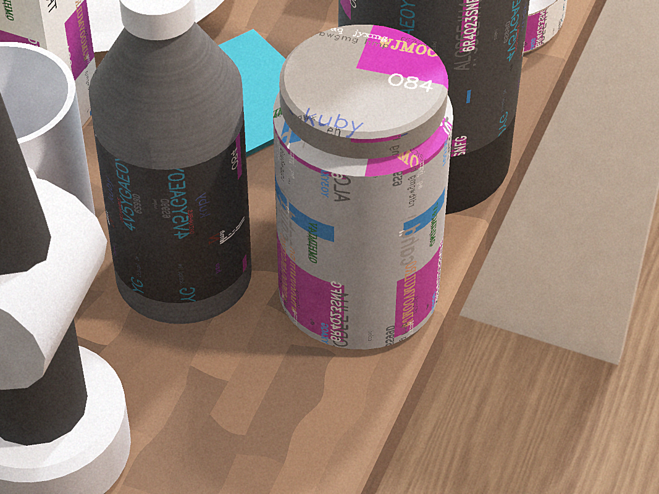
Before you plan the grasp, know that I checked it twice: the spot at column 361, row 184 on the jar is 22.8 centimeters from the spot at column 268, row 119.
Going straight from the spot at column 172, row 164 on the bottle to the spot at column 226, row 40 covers 26.6 centimeters.
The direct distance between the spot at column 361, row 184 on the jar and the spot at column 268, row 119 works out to 22.8 centimeters.
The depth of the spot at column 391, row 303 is 84 centimeters.
